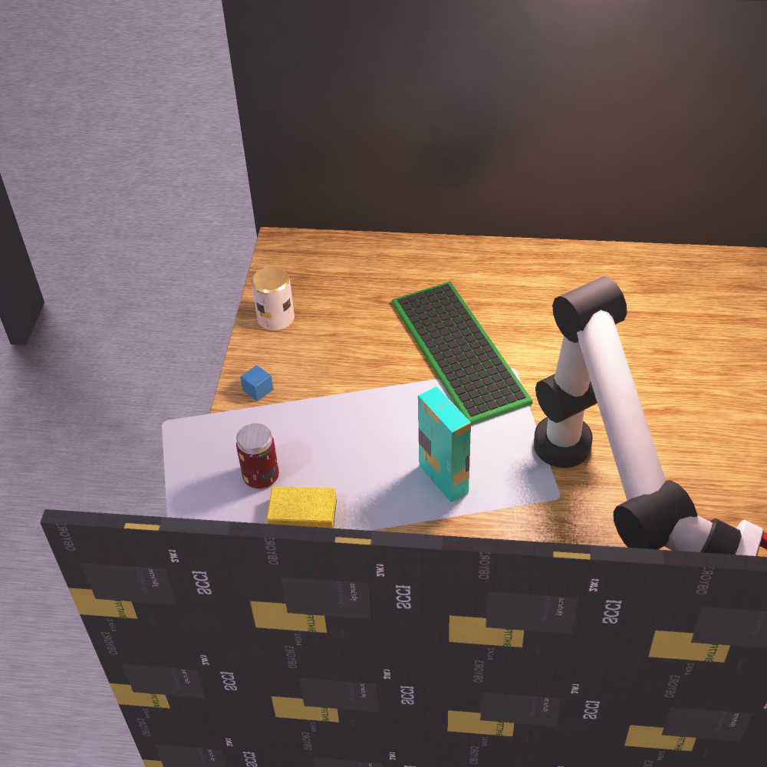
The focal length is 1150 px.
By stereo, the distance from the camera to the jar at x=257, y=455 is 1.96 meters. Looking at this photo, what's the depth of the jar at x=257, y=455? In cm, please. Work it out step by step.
Distance ≈ 196.0 cm (from the question)
Answer: 196.0 cm
